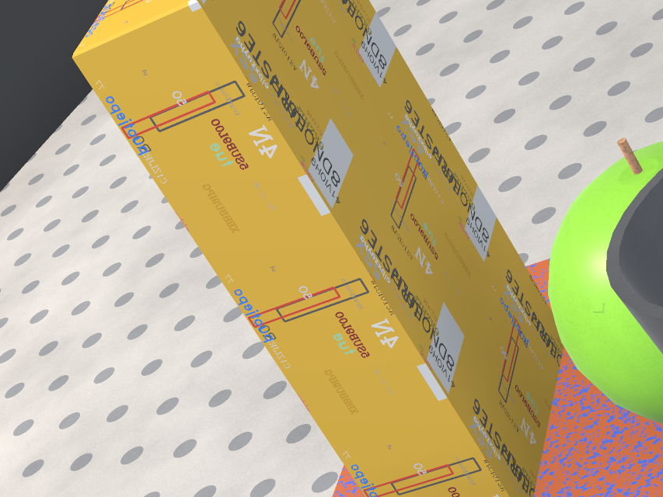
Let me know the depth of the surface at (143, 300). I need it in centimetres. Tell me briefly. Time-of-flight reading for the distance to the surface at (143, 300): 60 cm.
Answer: Seen from the camera, the surface at (143, 300) lies at a depth of 60 centimeters.
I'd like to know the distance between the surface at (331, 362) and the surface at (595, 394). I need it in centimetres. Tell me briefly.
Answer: Going straight from the surface at (331, 362) to the surface at (595, 394) covers 7 centimeters.
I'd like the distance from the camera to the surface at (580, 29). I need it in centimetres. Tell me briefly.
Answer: Seen from the camera, the surface at (580, 29) lies at a depth of 59.6 centimeters.
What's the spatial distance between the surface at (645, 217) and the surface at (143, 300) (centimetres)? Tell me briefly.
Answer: From the surface at (645, 217) to the surface at (143, 300) it is 29.7 centimeters.
